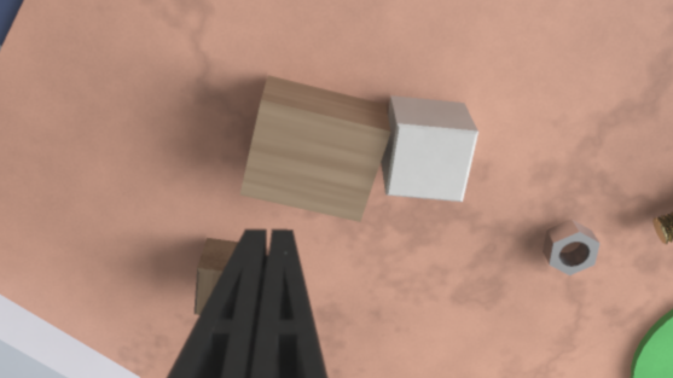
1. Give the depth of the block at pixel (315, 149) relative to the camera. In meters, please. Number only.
0.223
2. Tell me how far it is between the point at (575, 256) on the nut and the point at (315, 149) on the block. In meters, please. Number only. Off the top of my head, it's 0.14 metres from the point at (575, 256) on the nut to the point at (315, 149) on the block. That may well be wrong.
0.128
